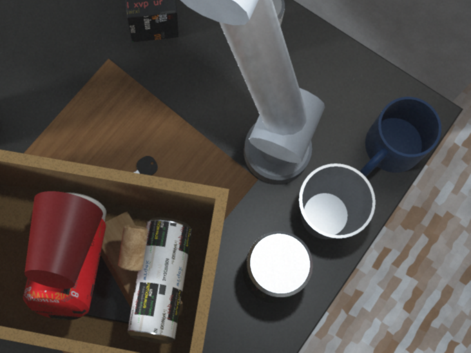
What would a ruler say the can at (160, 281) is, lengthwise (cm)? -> 13.7cm.
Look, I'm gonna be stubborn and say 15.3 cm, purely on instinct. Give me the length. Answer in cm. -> 13.7cm.
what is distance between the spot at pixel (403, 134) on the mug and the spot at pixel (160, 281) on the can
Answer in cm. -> 38.3cm.
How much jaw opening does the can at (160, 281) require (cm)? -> 5.2cm.
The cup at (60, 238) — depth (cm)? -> 101.7cm.
